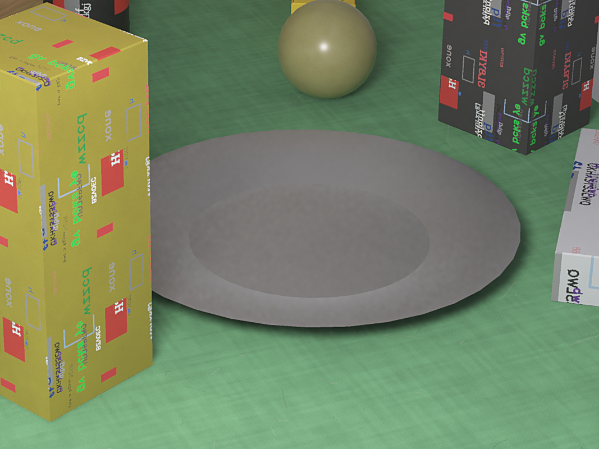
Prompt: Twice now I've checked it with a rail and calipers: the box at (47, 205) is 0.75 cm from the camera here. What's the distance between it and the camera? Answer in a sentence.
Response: It looks closer to 100.7 cm, so I'd double-check that 0.75 cm.

